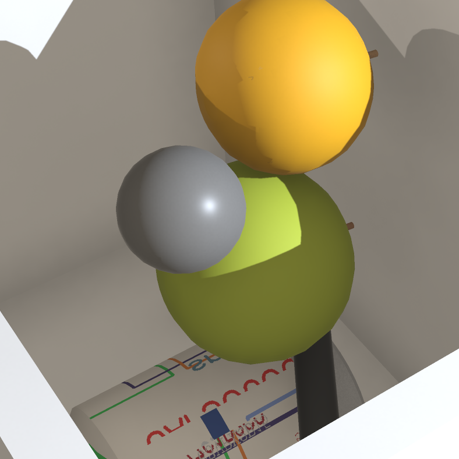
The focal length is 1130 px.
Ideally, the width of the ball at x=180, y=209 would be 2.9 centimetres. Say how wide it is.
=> ~3.9 centimetres
